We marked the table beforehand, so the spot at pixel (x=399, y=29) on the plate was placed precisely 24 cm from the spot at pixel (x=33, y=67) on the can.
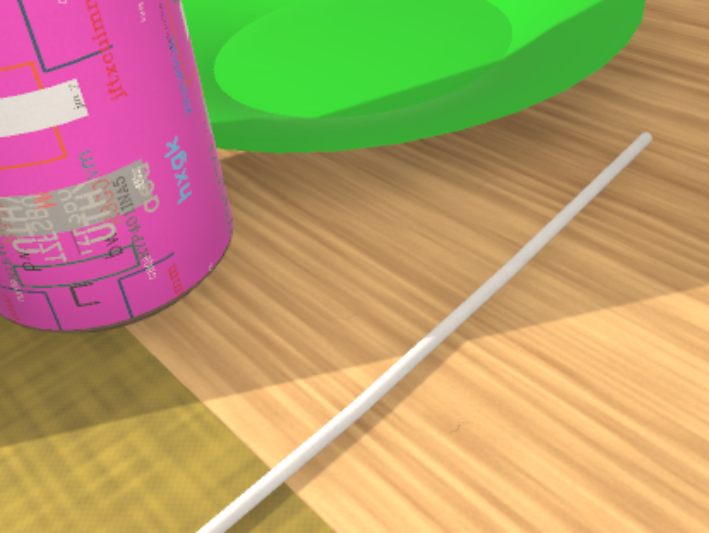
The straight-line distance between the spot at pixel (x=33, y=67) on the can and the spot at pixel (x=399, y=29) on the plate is 24 cm.
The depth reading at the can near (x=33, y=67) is 21.7 cm.
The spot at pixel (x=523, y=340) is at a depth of 25.7 cm.
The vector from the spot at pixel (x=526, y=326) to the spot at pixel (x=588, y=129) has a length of 11.5 cm.
